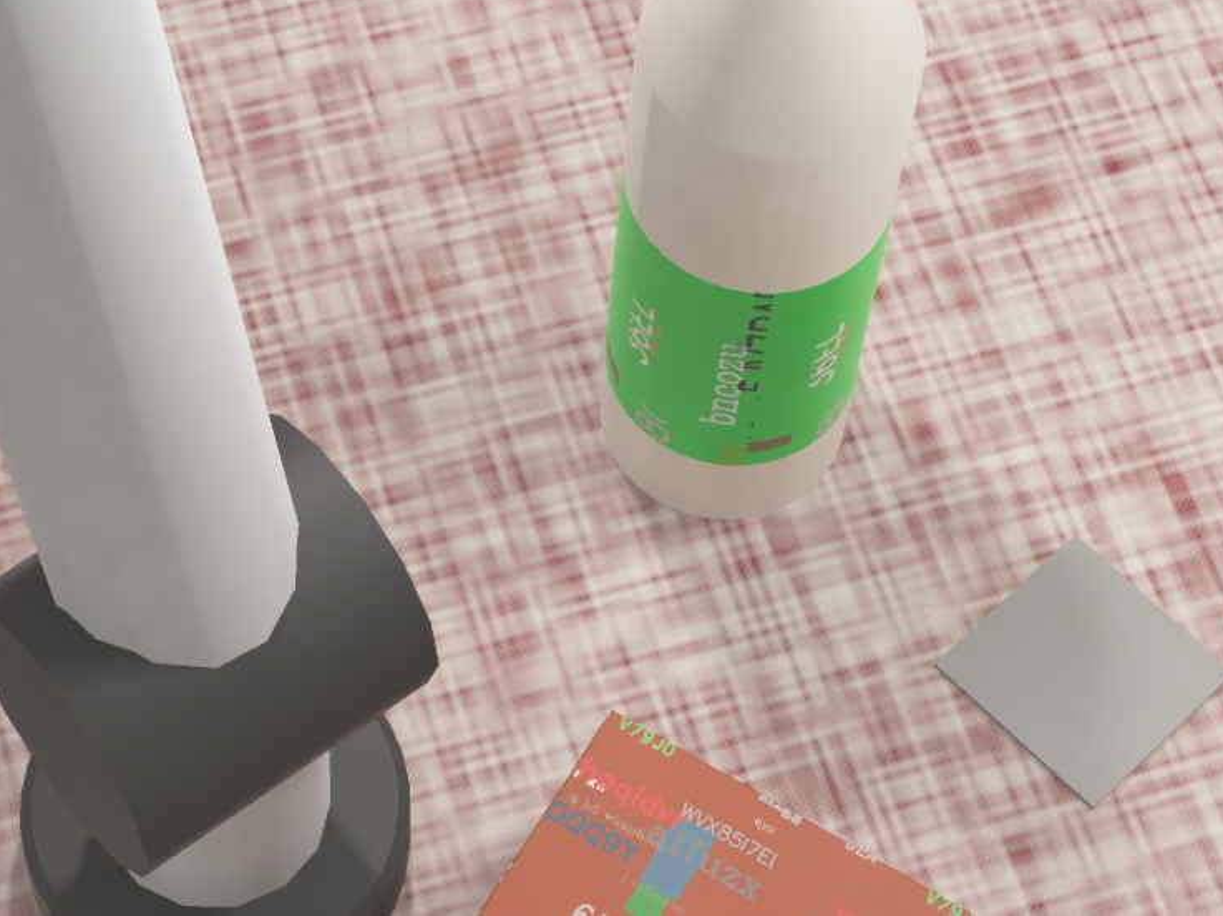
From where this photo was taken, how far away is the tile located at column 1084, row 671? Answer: The camera sees the tile located at column 1084, row 671 at a depth of 128.5 centimetres.
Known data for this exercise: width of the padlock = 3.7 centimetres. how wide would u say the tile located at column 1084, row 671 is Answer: The true width of the tile located at column 1084, row 671 is 7.2 centimetres.
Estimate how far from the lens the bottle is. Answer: Along the camera's viewing axis, the bottle is 113.3 centimetres out.
